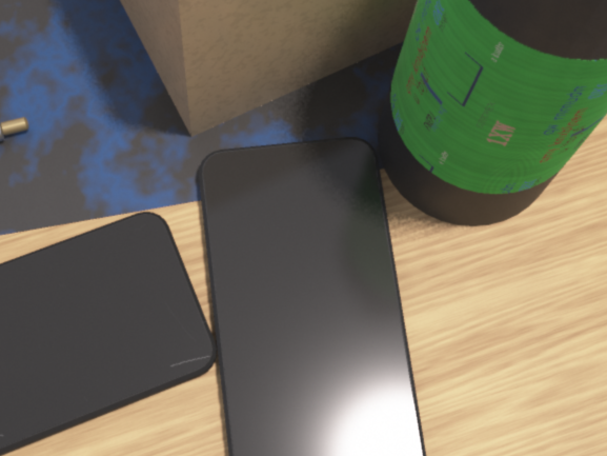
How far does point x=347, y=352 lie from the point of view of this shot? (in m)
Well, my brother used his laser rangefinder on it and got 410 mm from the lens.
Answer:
0.41 m.
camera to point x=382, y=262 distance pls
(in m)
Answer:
The camera is 0.422 m from point x=382, y=262.
